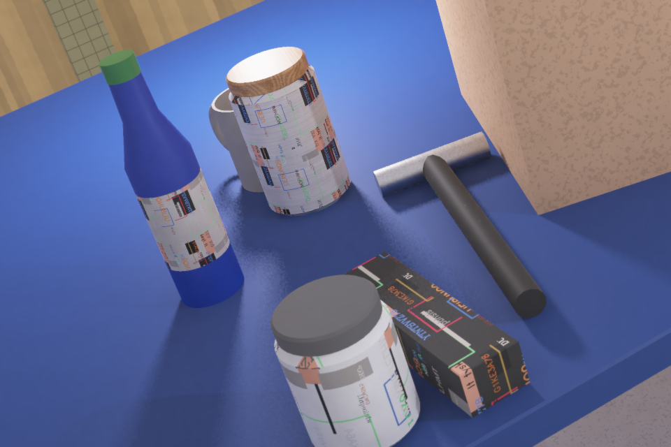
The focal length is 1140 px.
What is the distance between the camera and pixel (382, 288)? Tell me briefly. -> Somewhere near 87.5cm.
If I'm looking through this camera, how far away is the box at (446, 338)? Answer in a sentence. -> Its depth is about 79.4cm.
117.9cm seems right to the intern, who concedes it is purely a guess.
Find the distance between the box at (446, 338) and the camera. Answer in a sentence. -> I'd say 79.4cm.
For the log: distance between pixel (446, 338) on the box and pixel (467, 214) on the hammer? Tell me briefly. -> Looks like 18.9cm.
